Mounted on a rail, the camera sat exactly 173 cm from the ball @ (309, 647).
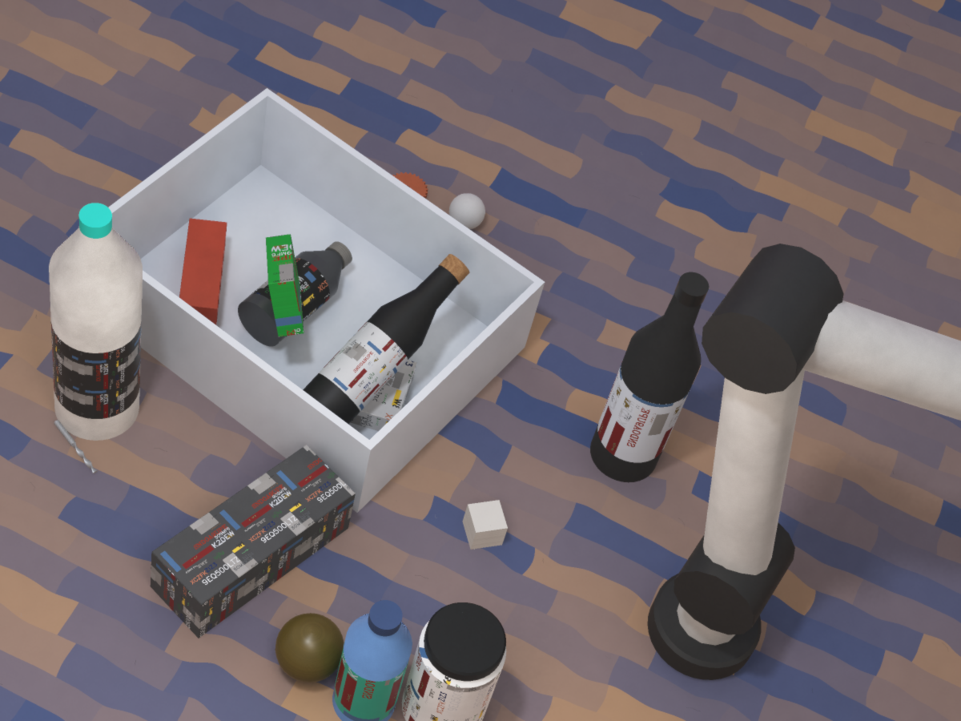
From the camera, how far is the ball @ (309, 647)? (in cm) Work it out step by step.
Depth ≈ 173.0 cm (as stated)
No estimate is needed, so the answer is 173.0 cm.
